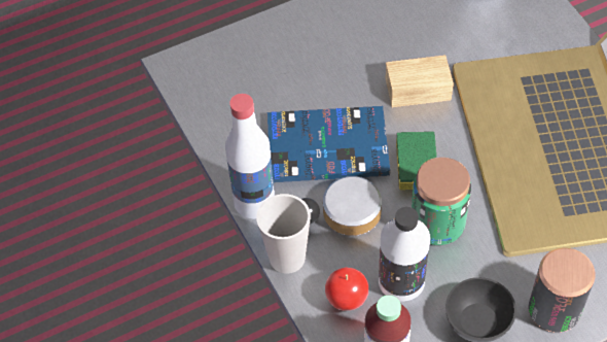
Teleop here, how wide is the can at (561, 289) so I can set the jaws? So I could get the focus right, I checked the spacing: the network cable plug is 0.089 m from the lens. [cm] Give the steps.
Depth: about 146.7 cm
Opposite edges: (535, 281), (587, 298)
Apparent size = sqrt((587 - 535)^2 + (298 - 281)^2) = 55 px
Focal length: about 1120 px
True size = depth * apparent size / focal length = 146.7 * 55 / 1120 = 7.2 cm
